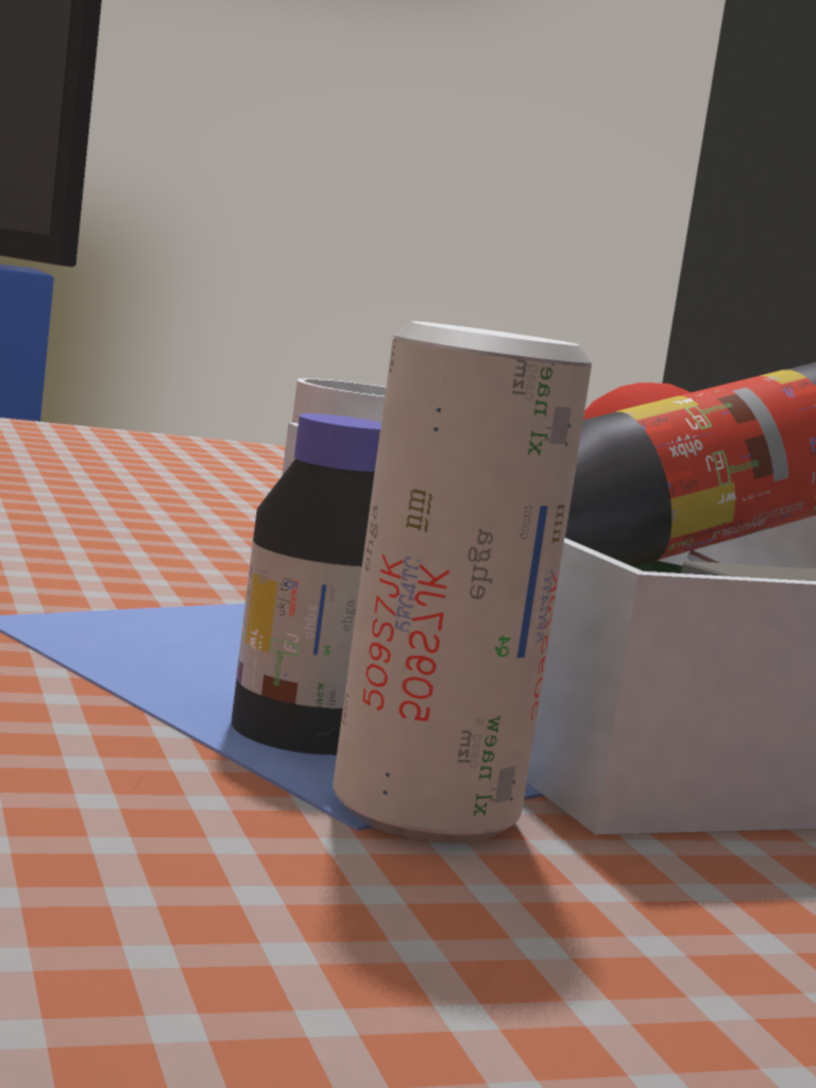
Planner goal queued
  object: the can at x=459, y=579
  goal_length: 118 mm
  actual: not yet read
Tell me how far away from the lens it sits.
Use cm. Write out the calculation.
True size ≈ 13.4 cm
Edges: (422, 840), (495, 332)
Apparent size = √((495 − 422)² + (840 − 332)²) = 513 px
Focal length ≈ 1510 px
Depth = focal length × true size ÷ apparent size = 1510 × 13.4 ÷ 513 = 39.4 cm
